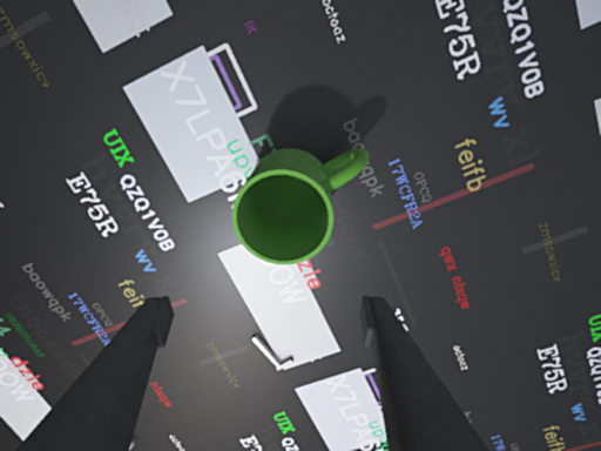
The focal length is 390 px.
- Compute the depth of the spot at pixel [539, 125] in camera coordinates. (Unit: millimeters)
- approx. 311 millimeters
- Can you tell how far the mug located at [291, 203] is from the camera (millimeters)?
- approx. 339 millimeters
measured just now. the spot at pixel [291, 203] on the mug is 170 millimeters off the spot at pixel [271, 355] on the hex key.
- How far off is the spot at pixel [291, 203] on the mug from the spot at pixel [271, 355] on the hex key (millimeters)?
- 170 millimeters
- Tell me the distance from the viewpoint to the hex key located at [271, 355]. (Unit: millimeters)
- approx. 417 millimeters
